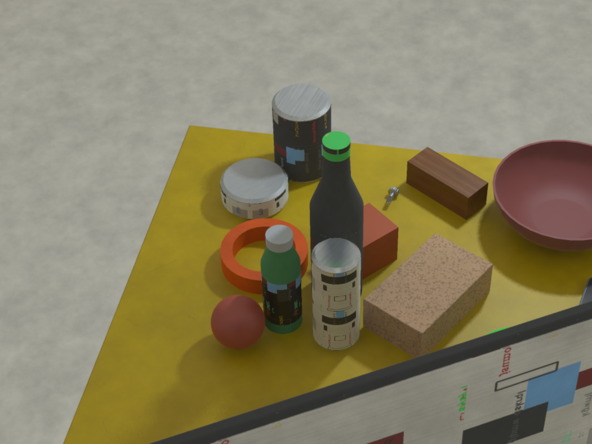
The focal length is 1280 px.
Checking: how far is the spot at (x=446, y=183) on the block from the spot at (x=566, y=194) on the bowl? approx. 0.16 m
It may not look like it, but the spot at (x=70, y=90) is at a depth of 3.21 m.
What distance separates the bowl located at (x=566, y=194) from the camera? approx. 1.61 m
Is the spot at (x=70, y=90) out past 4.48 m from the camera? no
